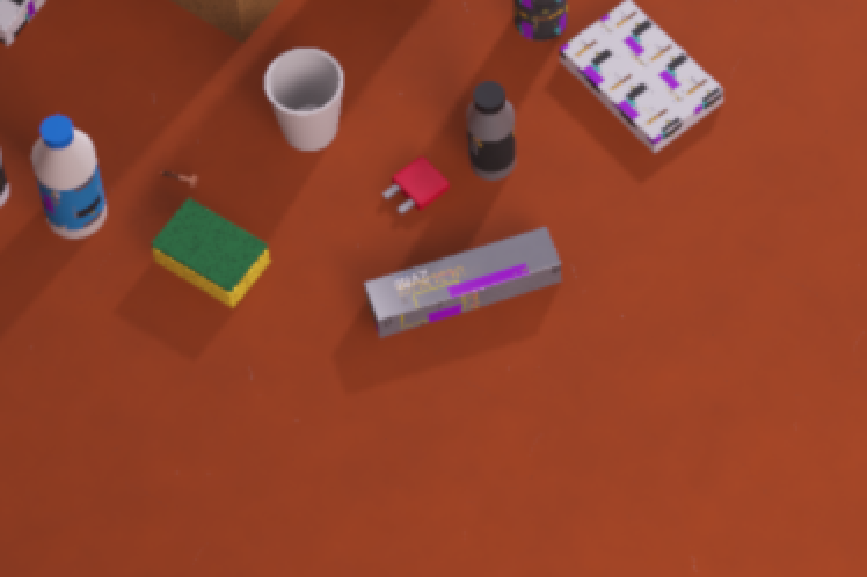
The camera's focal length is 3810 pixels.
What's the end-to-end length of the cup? Around 10 centimetres long.
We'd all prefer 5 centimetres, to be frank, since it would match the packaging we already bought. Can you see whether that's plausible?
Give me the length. close to 10 centimetres
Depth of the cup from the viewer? About 371 centimetres.
